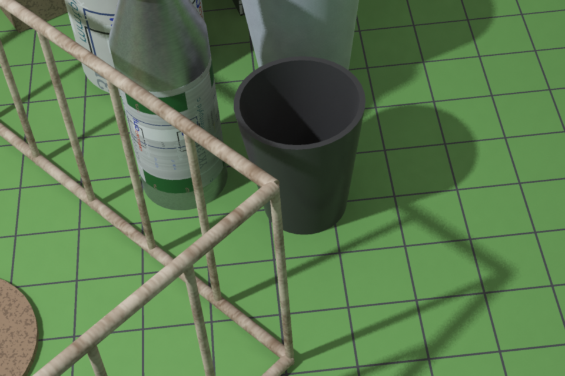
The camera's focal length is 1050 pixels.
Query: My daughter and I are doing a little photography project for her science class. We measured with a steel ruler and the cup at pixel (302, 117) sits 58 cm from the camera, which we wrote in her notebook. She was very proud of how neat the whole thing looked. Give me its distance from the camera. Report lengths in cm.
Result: 58 cm
